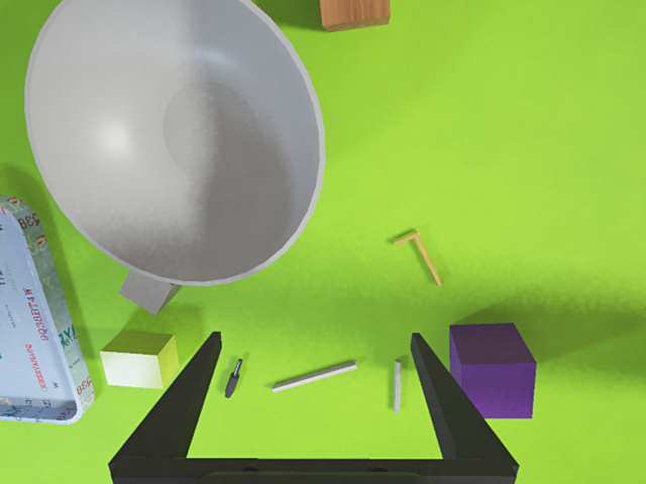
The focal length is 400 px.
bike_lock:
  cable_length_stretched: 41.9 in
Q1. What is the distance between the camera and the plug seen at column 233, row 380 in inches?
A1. 13.2

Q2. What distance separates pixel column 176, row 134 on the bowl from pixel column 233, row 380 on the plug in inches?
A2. 8

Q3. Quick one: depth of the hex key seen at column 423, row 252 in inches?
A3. 10.9

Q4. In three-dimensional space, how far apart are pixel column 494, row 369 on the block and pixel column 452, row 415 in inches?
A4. 5.7

